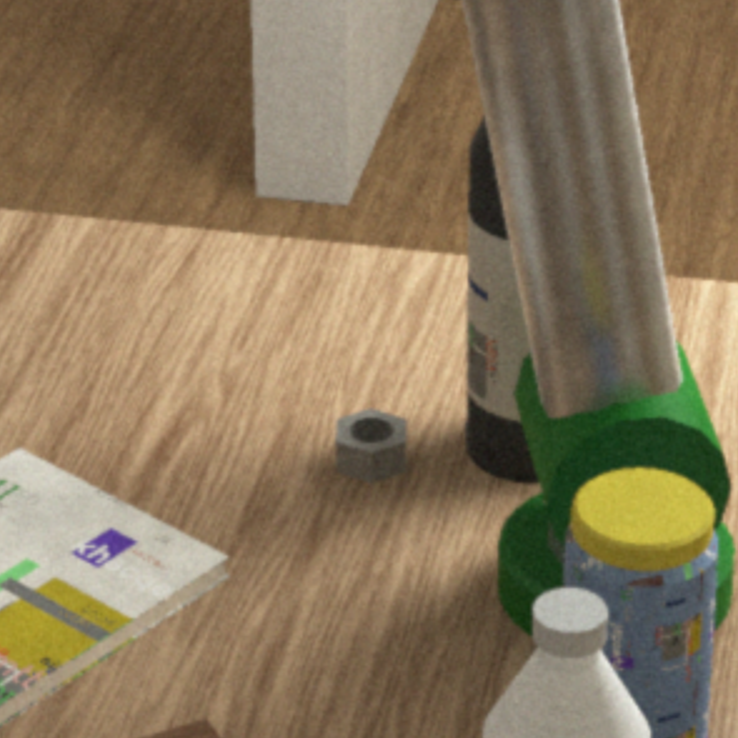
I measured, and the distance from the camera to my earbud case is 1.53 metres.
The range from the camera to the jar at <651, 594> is 1.46 metres.
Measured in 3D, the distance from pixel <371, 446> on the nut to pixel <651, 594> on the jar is 0.32 metres.
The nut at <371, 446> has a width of 0.04 metres.
